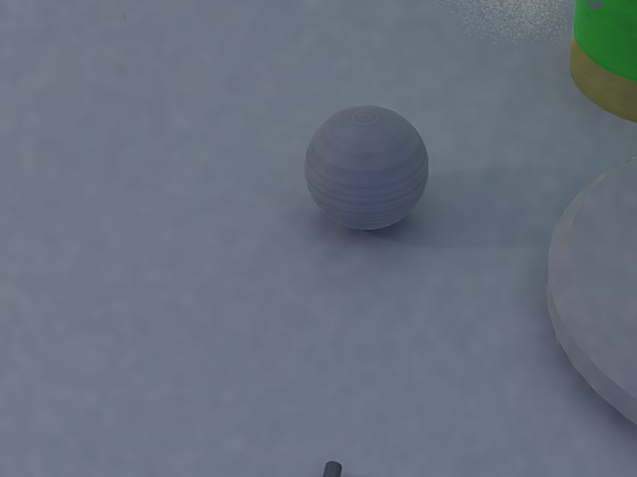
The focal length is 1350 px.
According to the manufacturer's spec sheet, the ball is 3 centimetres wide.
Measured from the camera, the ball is 32 centimetres away.
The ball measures 3 centimetres across.
